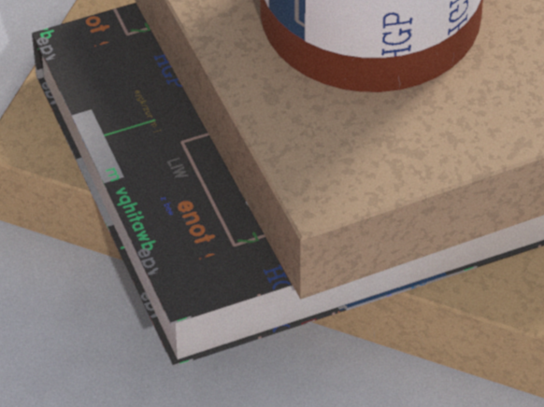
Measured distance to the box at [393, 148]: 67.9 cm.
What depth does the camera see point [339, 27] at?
67.4 cm
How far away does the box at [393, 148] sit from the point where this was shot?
67.9 cm
